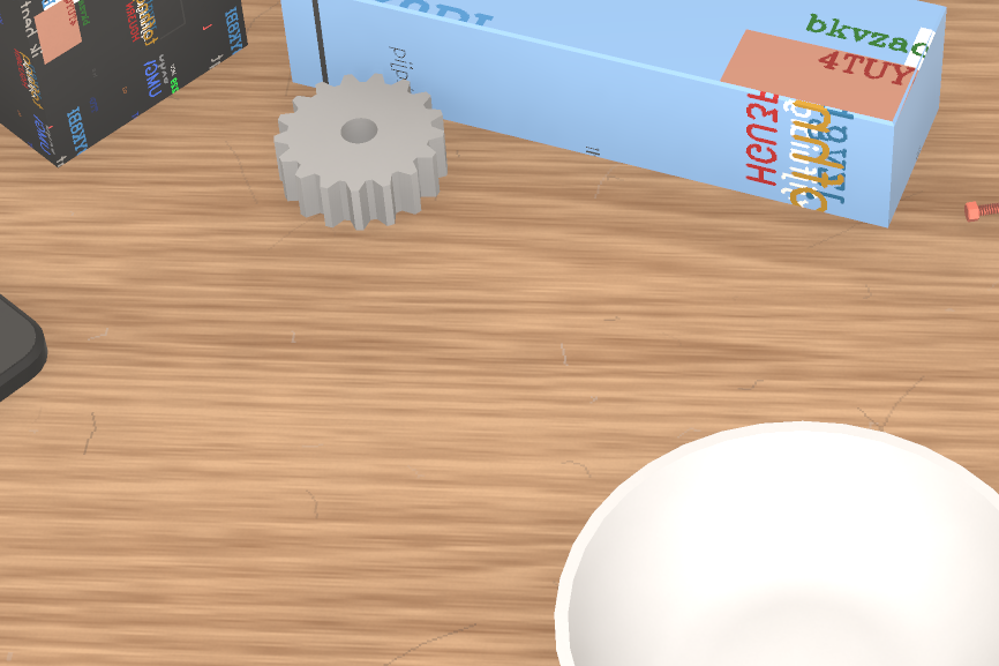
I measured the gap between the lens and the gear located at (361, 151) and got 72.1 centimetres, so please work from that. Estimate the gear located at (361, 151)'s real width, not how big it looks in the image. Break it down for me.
Depth = 72.1 cm (given)
Edge pixels: (278, 163), (445, 139)
Apparent size = √((445 - 278)² + (163 - 139)²) = 169 px
Focal length ≈ 2740 px
Real size = depth × apparent size / focal length = 72.1 × 169 / 2740 = 4.4 cm
